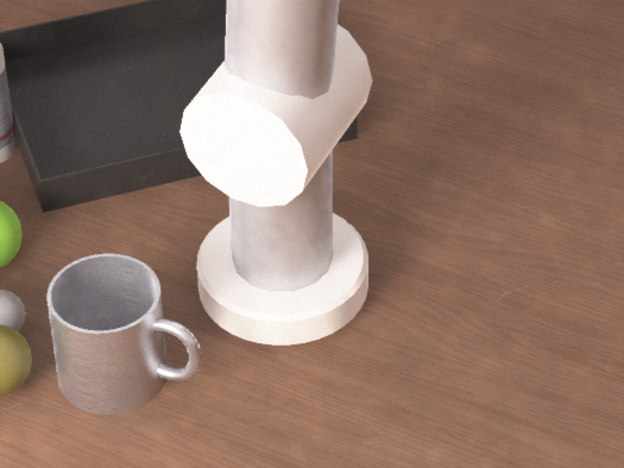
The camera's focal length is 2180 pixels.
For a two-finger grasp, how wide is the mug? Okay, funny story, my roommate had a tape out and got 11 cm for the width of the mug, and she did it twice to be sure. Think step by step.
Actual size ~ 11.0 cm (from the question)
No estimate is needed, so the answer is 11.0 cm.
